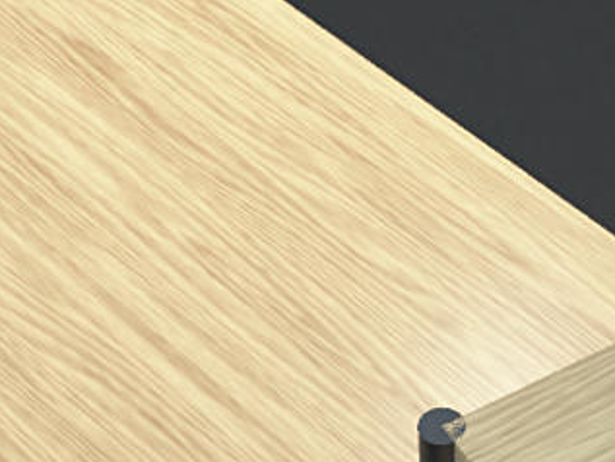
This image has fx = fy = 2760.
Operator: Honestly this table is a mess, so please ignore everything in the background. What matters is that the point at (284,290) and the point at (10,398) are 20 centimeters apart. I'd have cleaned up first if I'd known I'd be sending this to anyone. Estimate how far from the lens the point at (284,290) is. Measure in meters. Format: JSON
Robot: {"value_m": 1.88}
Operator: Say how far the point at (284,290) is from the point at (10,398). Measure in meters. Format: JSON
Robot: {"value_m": 0.2}
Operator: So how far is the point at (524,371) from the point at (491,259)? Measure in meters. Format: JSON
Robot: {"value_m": 0.1}
